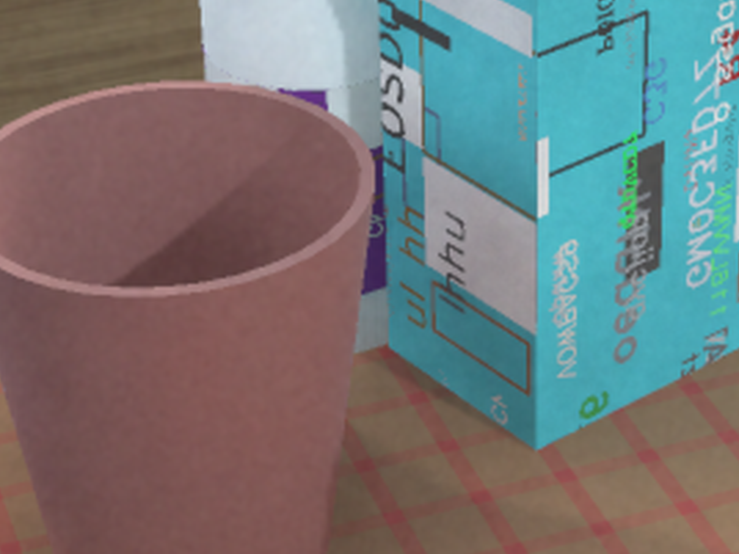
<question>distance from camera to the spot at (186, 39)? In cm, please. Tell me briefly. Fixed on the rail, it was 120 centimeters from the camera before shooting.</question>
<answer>Depth: 120 centimeters.</answer>
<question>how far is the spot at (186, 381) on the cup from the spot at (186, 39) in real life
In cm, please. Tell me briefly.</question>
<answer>It comes to 63 centimeters.</answer>
